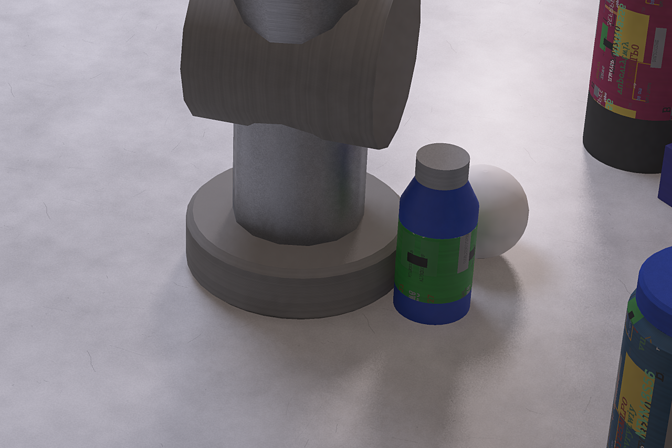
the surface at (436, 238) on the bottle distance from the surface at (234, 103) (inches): 5.3
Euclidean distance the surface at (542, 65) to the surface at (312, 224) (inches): 13.6
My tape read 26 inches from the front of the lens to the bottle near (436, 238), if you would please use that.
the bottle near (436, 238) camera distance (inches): 26
